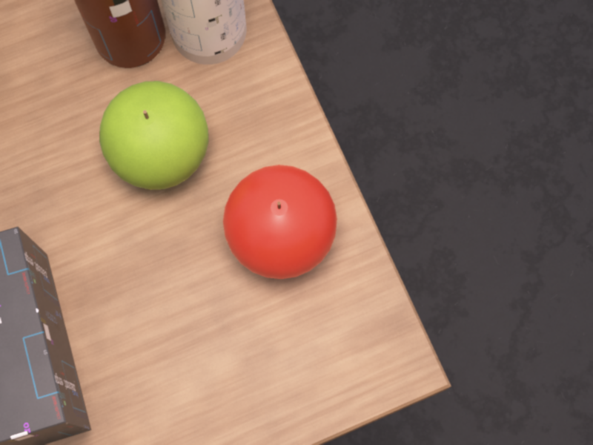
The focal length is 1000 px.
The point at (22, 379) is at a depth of 598 millimetres.
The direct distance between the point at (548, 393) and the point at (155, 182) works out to 917 millimetres.
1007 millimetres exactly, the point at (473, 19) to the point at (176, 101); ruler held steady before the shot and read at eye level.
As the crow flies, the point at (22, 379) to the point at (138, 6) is 250 millimetres.
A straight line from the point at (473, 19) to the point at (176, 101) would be 1007 millimetres long.
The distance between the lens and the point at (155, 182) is 668 millimetres.
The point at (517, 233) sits 1480 millimetres from the camera.
